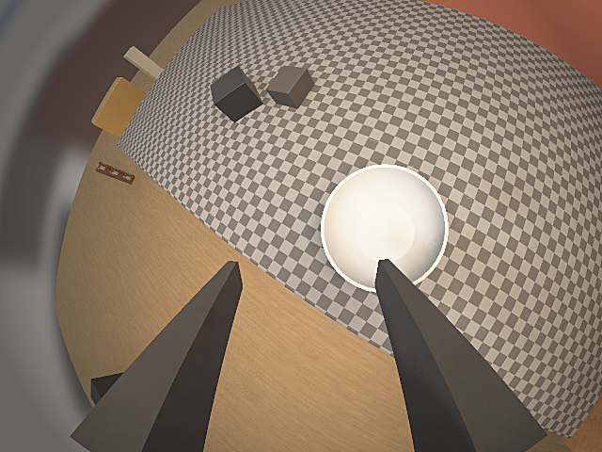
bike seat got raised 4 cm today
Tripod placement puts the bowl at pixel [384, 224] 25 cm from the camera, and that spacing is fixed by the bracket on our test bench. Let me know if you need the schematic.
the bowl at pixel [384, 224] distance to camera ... 25 cm.
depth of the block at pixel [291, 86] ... 29 cm.
